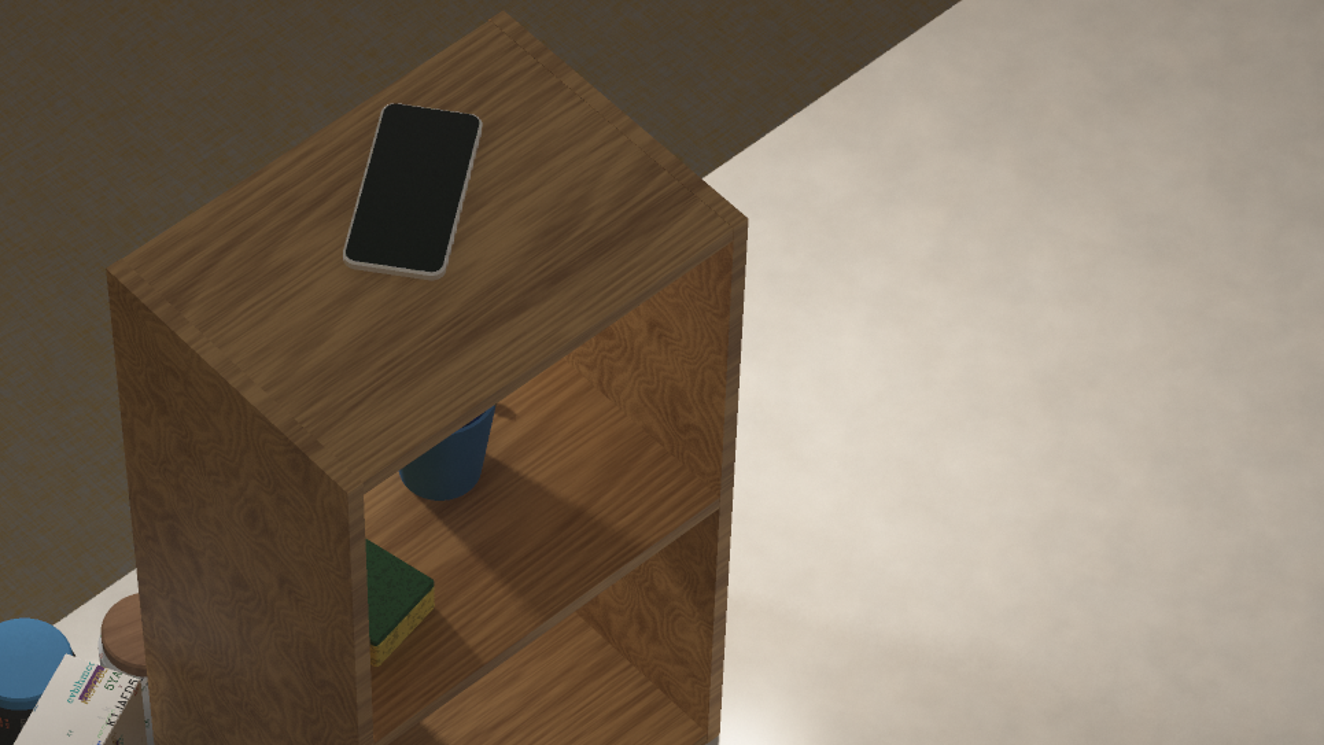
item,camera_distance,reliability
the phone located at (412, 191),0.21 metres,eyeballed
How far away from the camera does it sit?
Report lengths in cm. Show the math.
Physical size ≈ 7.3 cm
Endpoints: (363, 178), (462, 204)
Size in pixels = √((462 - 363)² + (204 - 178)²) = 102 px
Focal length ≈ 5170 px
Distance from the camera = focal length · physical size / size in pixels = 5170 · 7.3 / 102 = 370.0 cm
